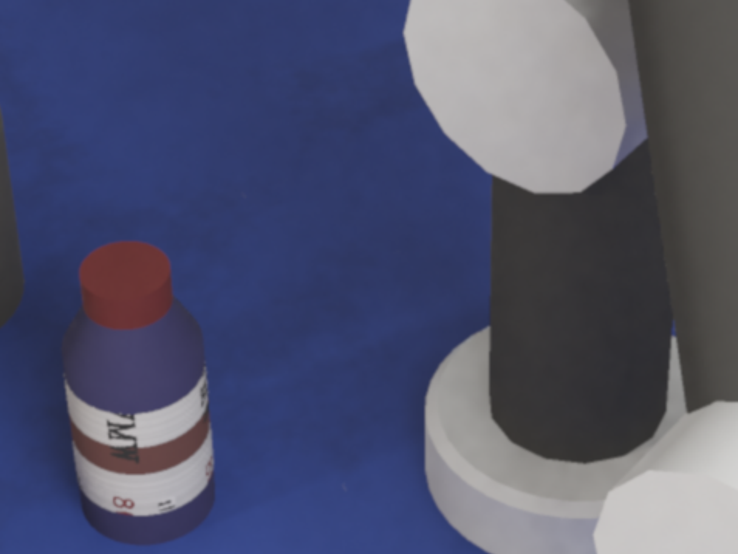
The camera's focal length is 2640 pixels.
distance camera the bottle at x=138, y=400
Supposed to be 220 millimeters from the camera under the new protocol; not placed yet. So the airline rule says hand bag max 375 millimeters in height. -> approx. 875 millimeters
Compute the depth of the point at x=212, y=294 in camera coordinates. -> approx. 1020 millimeters
